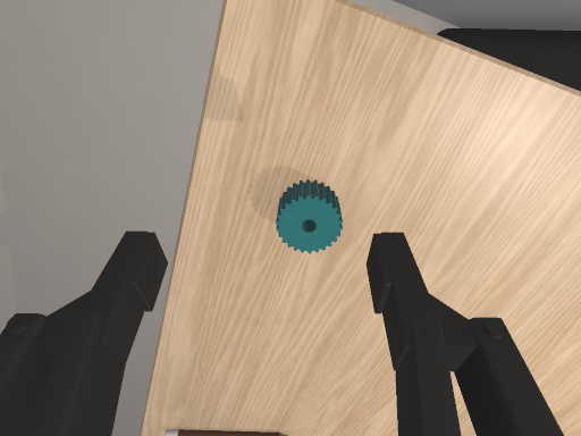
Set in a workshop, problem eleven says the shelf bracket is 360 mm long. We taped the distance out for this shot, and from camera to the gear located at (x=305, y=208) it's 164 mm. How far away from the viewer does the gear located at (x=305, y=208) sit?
164 mm from the camera.

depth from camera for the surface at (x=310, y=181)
Depth: 178 mm.

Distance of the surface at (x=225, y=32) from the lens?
The camera is 146 mm from the surface at (x=225, y=32).

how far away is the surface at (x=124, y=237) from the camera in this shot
It's 103 mm away.

